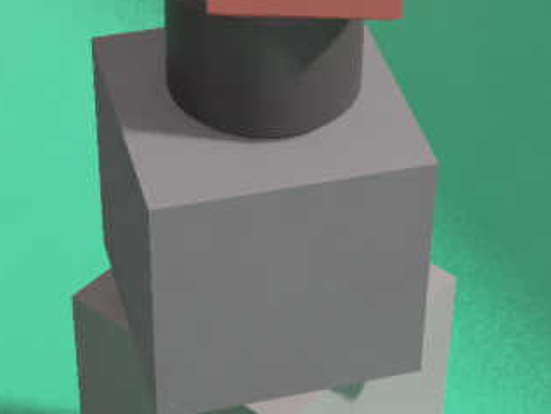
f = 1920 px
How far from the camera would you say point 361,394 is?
I'd say 32cm.
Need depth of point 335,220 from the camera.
That's 28cm.
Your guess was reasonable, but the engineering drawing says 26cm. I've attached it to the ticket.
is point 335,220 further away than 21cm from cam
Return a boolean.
True
